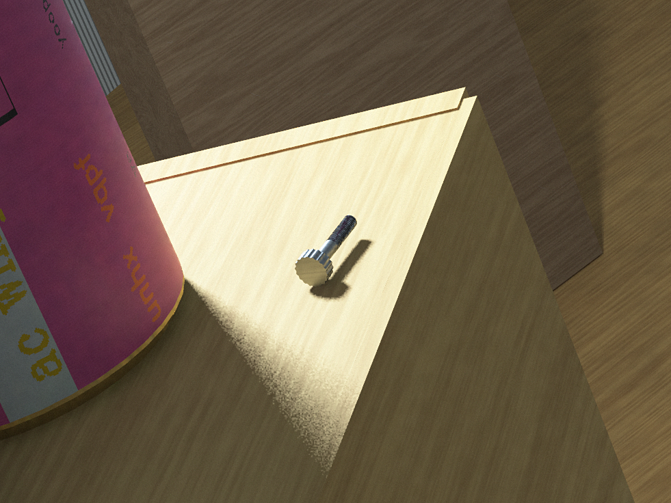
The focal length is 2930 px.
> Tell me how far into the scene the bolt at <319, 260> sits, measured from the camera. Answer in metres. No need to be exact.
0.58
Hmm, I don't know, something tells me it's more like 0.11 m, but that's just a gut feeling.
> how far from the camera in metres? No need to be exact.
0.58
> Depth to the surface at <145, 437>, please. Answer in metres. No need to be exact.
0.55
